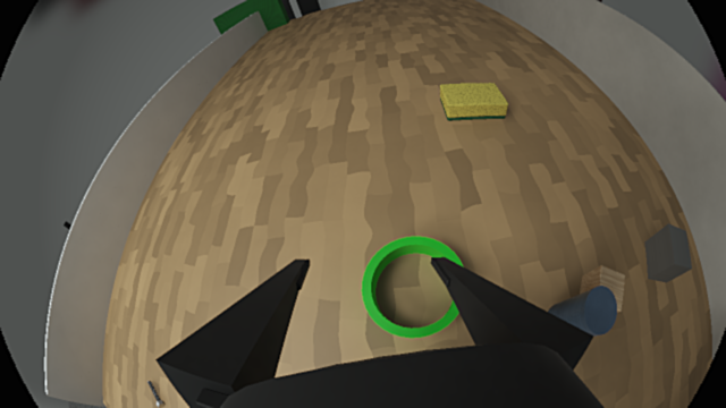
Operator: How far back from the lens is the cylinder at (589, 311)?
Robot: 10.3 cm
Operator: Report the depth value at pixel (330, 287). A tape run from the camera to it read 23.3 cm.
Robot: 23.3 cm
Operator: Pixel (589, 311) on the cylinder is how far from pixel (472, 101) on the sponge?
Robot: 29.4 cm
